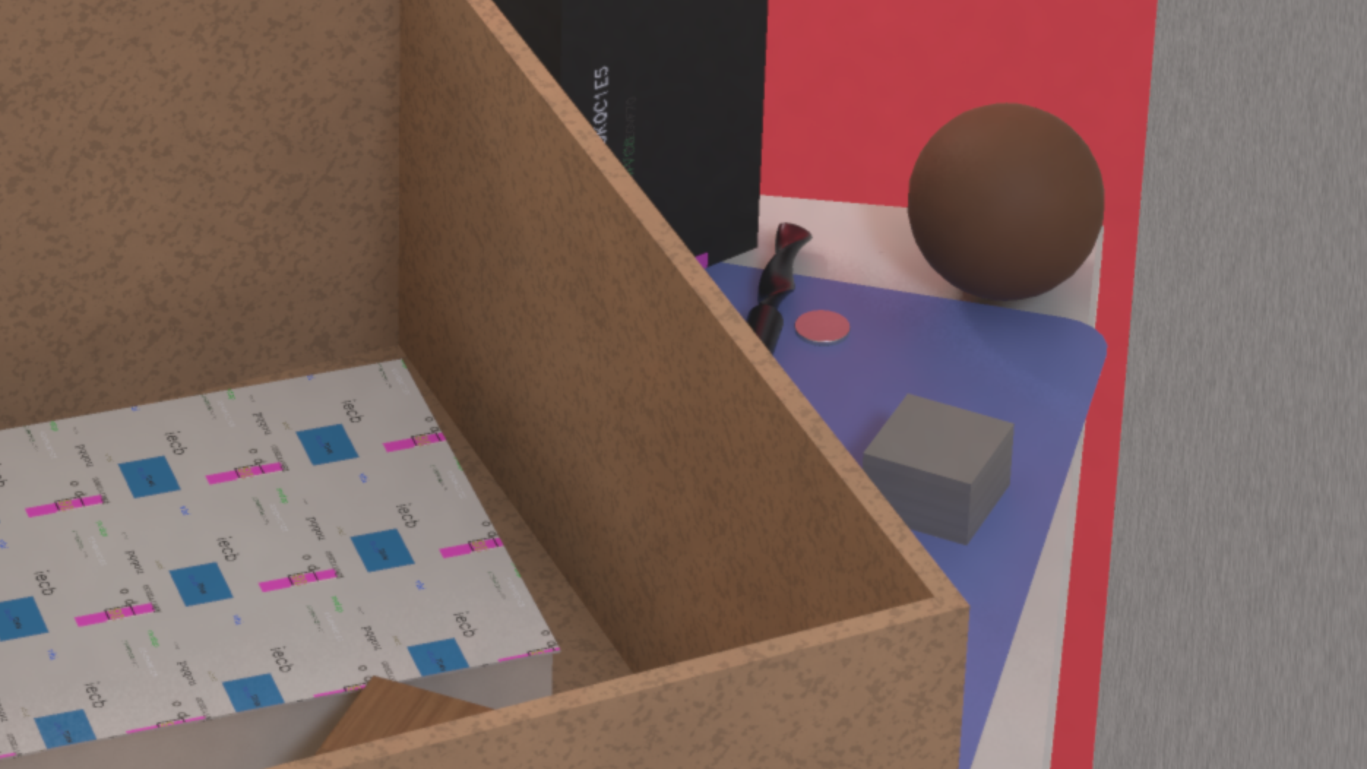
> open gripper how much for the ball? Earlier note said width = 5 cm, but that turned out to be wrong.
about 7 cm
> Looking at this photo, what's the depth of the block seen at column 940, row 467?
about 210 cm
